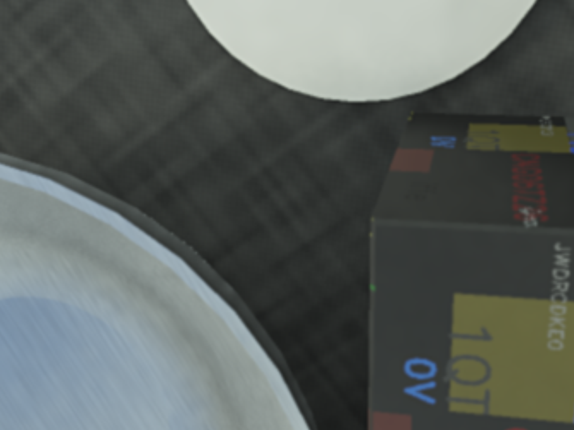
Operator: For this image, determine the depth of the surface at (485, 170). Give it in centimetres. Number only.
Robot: 18.1
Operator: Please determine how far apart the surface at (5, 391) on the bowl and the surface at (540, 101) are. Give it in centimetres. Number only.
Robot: 16.3
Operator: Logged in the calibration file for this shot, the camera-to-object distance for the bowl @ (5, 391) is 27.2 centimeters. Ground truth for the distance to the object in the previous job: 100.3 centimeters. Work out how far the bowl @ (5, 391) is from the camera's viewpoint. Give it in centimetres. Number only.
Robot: 27.2
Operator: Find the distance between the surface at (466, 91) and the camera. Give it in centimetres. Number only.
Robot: 22.3
